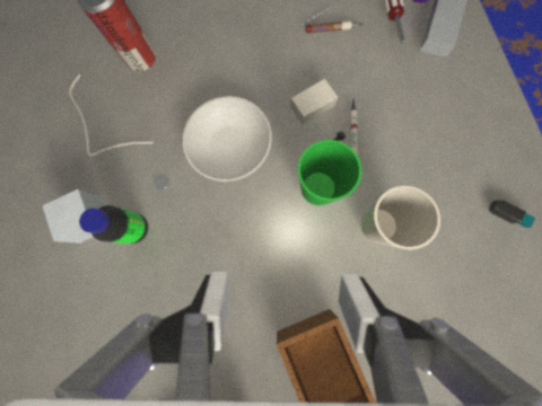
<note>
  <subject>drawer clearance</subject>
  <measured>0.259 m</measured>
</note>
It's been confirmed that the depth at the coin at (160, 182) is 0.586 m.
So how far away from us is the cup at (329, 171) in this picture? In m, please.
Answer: 0.561 m
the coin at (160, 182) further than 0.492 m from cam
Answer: yes
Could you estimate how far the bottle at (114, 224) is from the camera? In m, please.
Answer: 0.466 m
